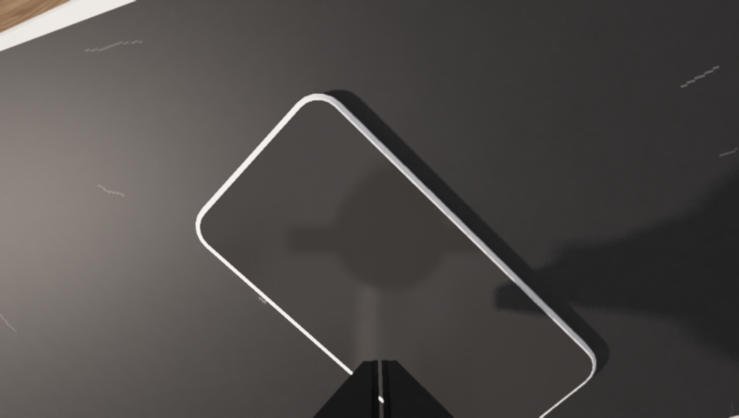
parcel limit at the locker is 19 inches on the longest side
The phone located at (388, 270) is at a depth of 7 inches.
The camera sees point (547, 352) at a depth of 7 inches.
